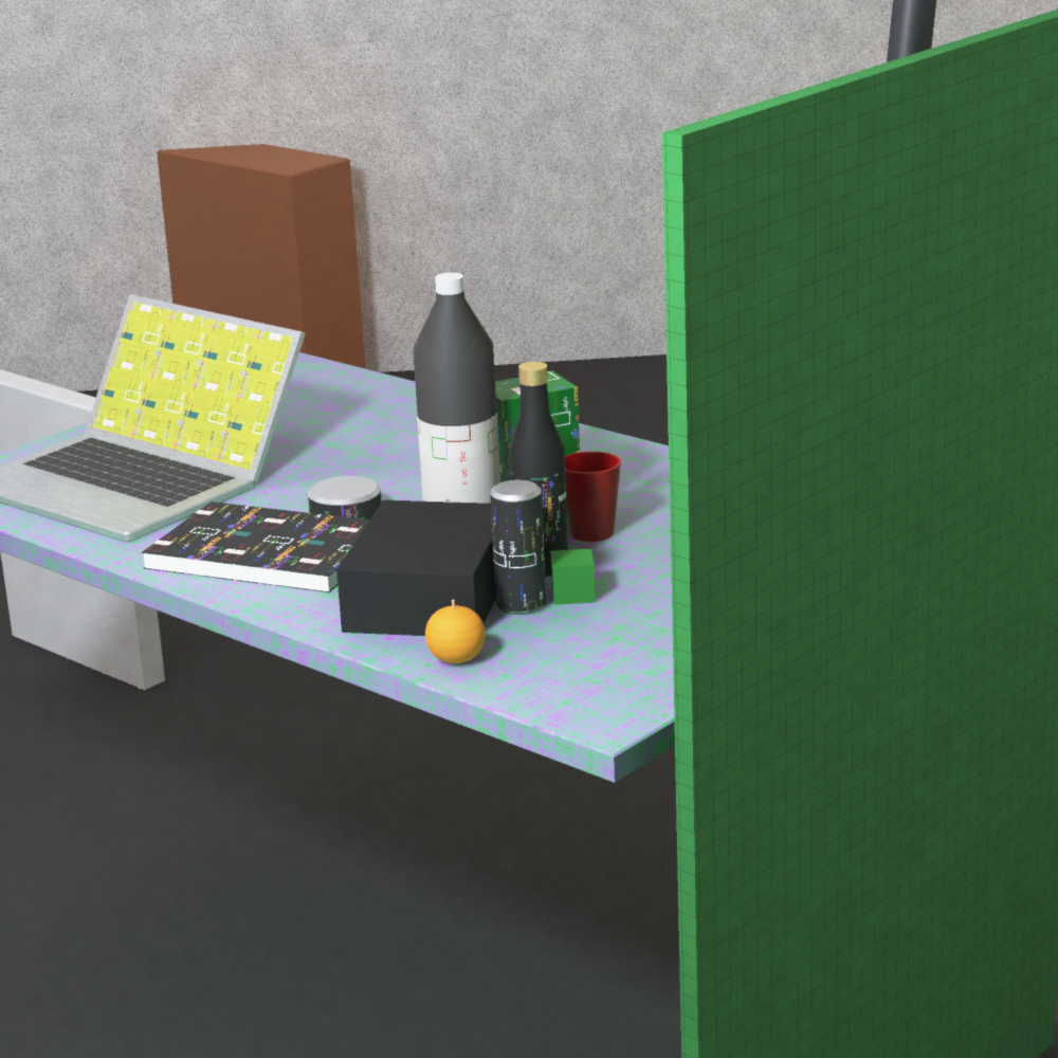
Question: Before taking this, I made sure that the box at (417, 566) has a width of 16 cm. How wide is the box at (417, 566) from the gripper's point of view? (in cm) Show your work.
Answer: True size = 16.0 cm (your figure)
Answer: 16.0 cm
